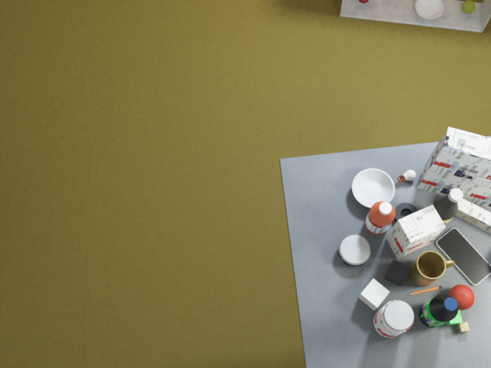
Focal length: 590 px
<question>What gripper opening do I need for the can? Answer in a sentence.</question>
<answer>Width-wise, the can comes in at 0.08 m.</answer>
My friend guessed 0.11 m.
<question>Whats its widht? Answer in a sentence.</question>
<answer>The span of the can from edge to edge is 0.08 m.</answer>
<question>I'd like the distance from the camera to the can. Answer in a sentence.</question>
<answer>The depth of the can is 1.55 m.</answer>
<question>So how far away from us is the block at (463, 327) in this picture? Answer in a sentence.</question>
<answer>Seen from the camera, the block at (463, 327) lies at a depth of 1.48 m.</answer>
